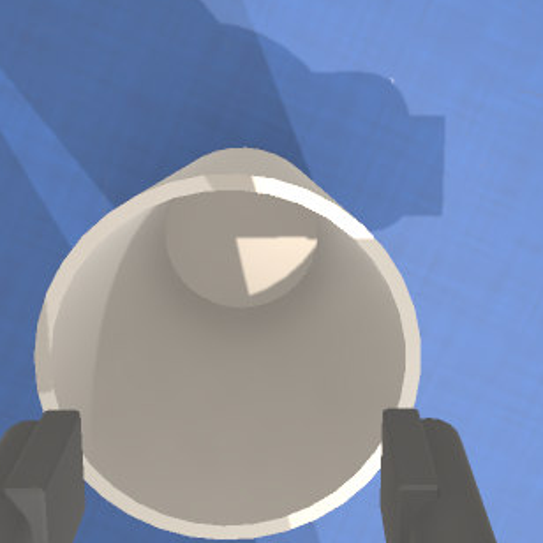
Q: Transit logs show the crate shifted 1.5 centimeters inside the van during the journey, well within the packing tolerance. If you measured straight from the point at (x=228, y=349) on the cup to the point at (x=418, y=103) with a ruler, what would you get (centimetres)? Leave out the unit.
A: 9.2
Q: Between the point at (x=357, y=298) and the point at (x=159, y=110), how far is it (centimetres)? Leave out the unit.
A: 9.2
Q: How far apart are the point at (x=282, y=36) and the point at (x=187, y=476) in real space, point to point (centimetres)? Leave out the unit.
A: 13.4
